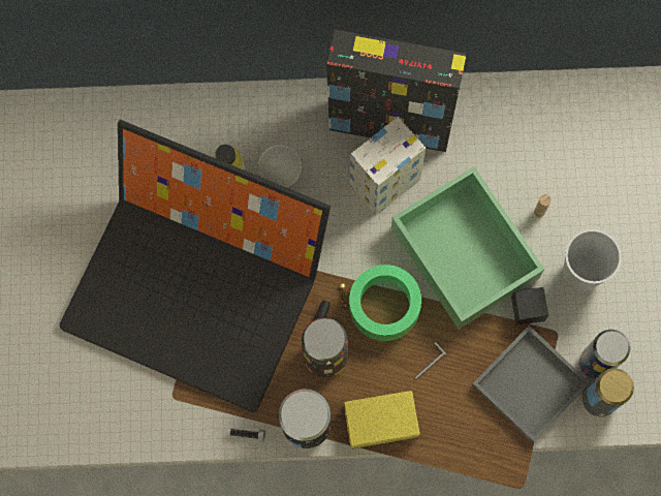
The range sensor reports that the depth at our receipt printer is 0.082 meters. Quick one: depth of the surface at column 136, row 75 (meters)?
approximately 2.39 meters

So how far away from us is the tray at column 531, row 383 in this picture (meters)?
approximately 2.12 meters

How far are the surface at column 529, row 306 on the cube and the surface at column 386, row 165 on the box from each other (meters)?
approximately 0.31 meters

